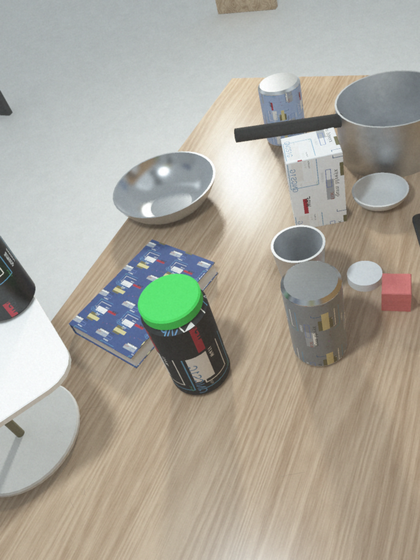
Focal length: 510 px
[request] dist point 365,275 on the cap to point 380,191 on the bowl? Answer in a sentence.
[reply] That's roughly 0.187 m.
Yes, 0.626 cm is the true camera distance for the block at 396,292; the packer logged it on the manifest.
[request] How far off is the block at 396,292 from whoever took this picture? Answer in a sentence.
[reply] About 0.626 m, going by the photo. Is 0.626 cm a typo?
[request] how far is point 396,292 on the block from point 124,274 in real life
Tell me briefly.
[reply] Around 0.391 m, point to point.
